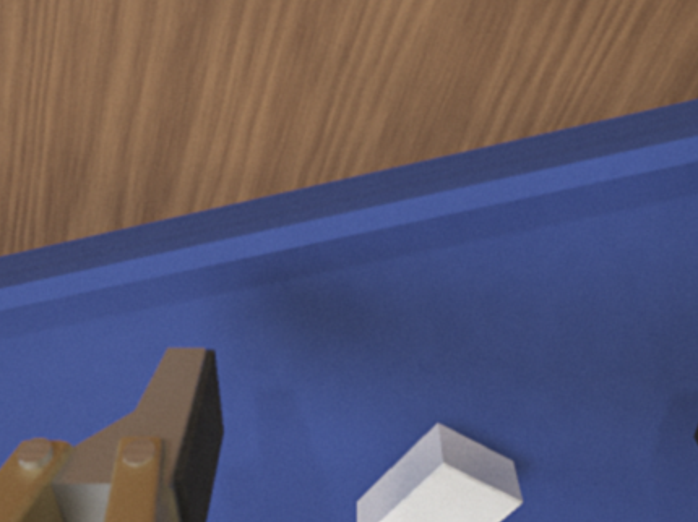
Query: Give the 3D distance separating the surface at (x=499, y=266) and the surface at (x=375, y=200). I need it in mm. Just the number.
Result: 37
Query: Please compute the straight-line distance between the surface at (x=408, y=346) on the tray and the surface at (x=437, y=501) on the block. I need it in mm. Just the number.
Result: 42
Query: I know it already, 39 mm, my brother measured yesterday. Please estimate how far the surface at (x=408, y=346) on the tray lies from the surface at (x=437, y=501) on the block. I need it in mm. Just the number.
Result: 39
